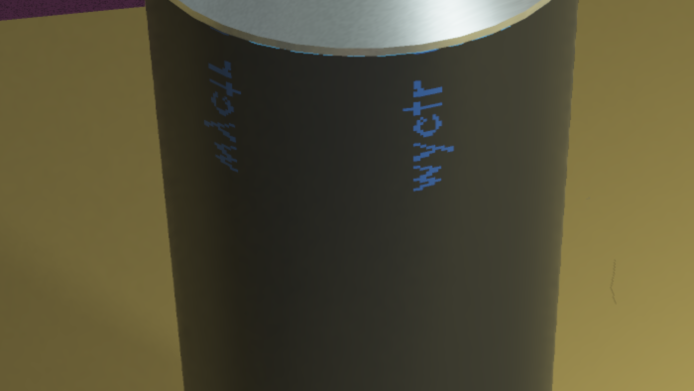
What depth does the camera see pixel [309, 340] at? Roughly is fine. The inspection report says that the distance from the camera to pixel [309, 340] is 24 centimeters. 24 centimeters
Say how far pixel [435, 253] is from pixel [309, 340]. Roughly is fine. 2 centimeters
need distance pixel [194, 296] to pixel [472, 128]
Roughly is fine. 5 centimeters
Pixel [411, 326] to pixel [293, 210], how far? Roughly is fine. 2 centimeters
